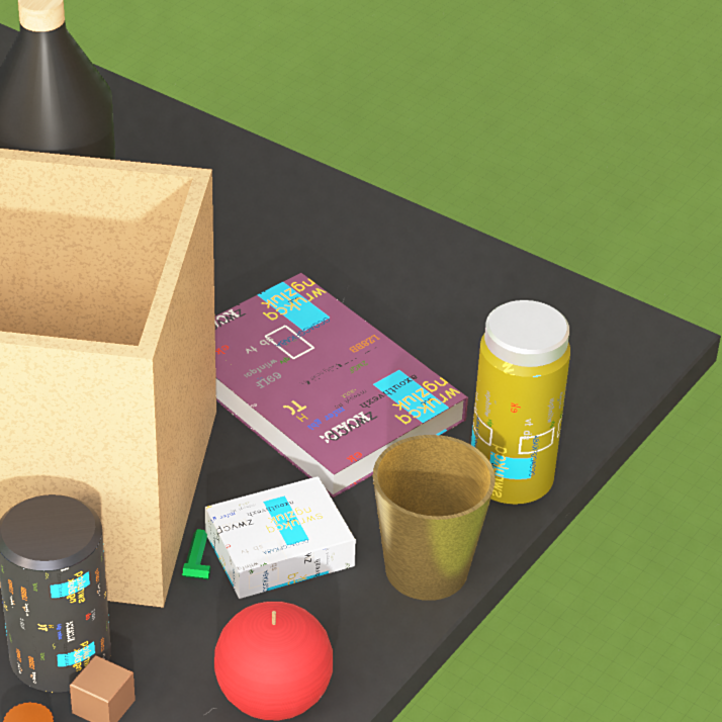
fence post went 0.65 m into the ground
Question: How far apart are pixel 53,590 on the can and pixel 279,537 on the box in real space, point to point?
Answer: roughly 0.2 m

